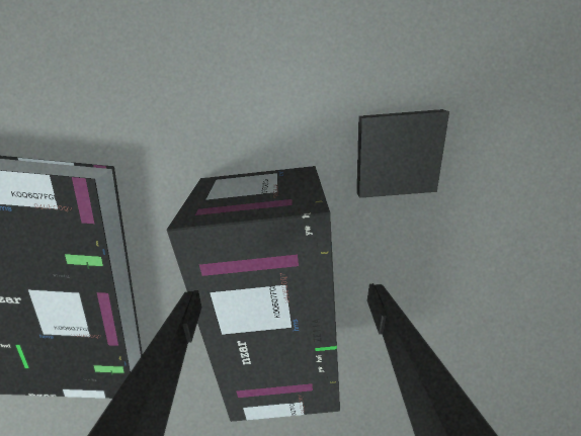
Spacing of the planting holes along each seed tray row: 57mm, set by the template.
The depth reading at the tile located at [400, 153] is 208mm.
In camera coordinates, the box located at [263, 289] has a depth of 176mm.
